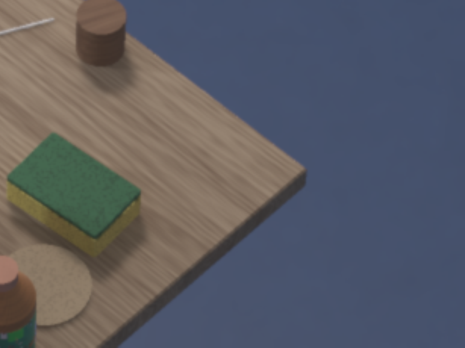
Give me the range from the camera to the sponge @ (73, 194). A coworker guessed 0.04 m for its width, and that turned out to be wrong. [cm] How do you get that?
Actual size ≈ 7.6 cm
Edge pixels: (51, 227), (95, 160)
Size in pixels = sqrt((95 - 51)^2 + (227 - 160)^2) = 80 px
Focal length ≈ 3560 px
Depth = focal length * actual size / size in pixels = 3560 * 7.6 / 80 = 338.2 cm
